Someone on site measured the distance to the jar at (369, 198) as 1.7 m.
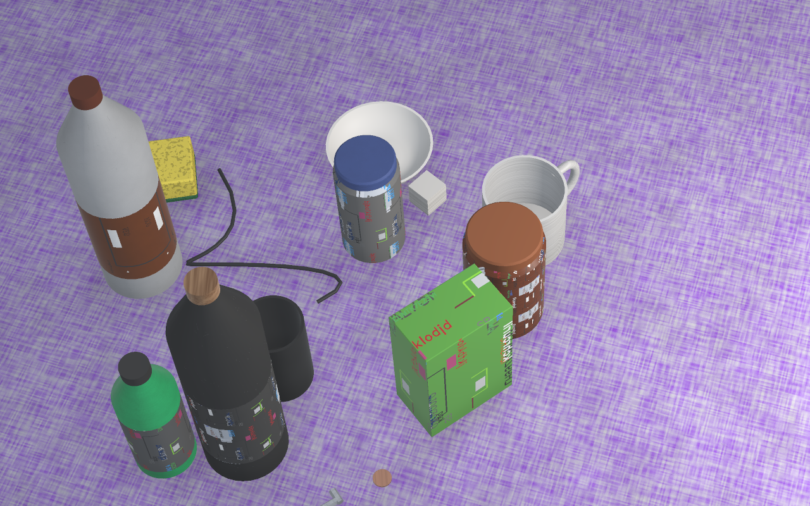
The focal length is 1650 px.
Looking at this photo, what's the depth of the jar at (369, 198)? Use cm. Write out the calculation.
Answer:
Distance ≈ 170.0 cm (your figure)
So the depth is 170.0 cm.
